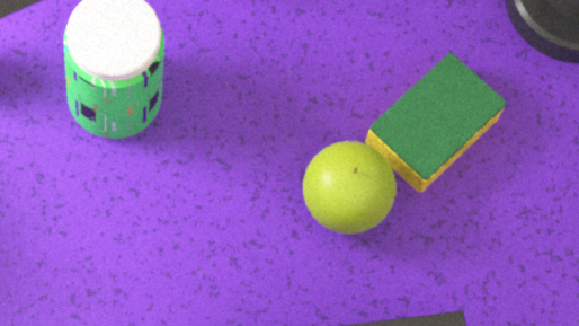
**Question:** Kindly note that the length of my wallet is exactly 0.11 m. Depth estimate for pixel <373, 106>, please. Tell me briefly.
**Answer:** The camera sees pixel <373, 106> at a depth of 1.56 m.

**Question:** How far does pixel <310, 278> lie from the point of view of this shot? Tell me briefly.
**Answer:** Pixel <310, 278> sits 1.5 m from the camera.

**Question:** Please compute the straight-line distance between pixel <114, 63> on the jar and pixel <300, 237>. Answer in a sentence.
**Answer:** Measured in 3D, the distance from pixel <114, 63> on the jar to pixel <300, 237> is 0.23 m.

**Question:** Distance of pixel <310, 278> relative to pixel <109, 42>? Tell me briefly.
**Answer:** Between pixel <109, 42> and pixel <310, 278>, the distance is 0.27 m.

